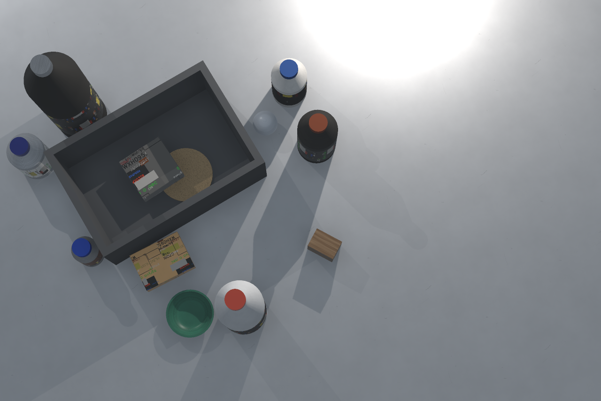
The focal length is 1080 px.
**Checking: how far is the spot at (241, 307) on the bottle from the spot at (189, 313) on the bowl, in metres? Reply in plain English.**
The 3D distance between the spot at (241, 307) on the bottle and the spot at (189, 313) on the bowl comes to 0.31 m.

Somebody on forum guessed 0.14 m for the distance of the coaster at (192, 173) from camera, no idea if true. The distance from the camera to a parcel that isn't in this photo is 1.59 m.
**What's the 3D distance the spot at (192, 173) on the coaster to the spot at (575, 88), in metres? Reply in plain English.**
Between the spot at (192, 173) on the coaster and the spot at (575, 88), the distance is 0.69 m.

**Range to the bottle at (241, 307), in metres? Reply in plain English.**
The bottle at (241, 307) is at a depth of 1.53 m.

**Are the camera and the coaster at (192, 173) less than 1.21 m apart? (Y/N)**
N

